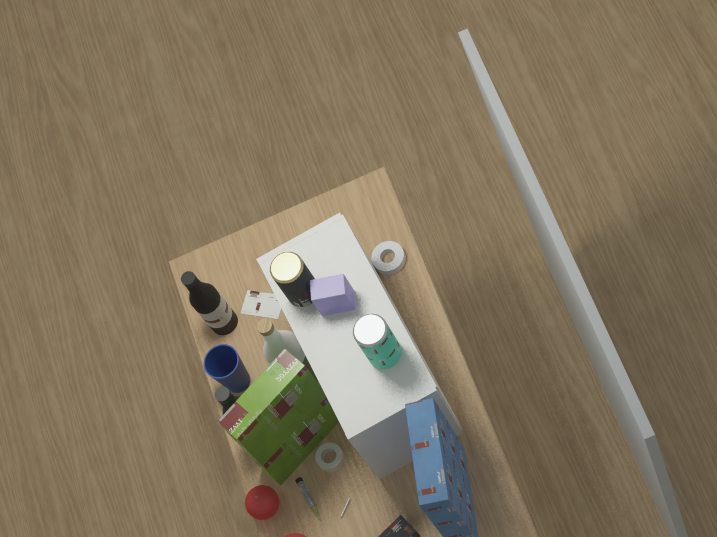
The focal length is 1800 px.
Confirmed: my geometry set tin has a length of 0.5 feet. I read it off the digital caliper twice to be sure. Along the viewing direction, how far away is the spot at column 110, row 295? The spot at column 110, row 295 is at a depth of 15.9 feet.
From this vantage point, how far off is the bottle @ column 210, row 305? The camera sees the bottle @ column 210, row 305 at a depth of 12 feet.
